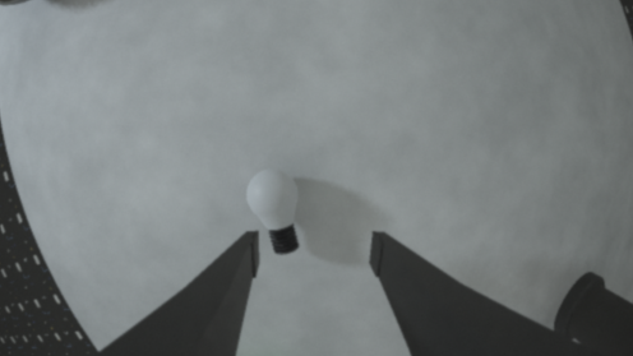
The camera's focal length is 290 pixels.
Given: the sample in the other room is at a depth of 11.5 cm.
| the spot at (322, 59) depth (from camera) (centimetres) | 17.7 |
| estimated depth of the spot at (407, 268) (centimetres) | 9.4 |
